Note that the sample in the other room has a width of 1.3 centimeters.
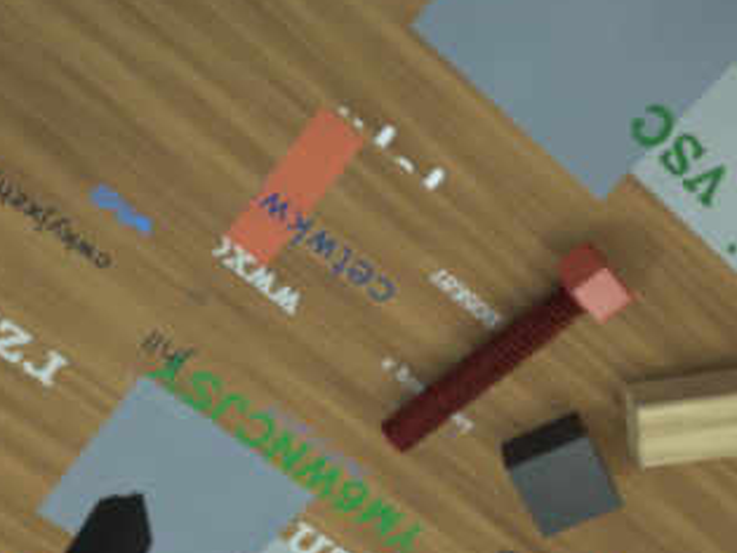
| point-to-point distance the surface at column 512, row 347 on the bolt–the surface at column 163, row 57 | 15.5 centimeters. |
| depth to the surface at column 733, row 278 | 24.1 centimeters. |
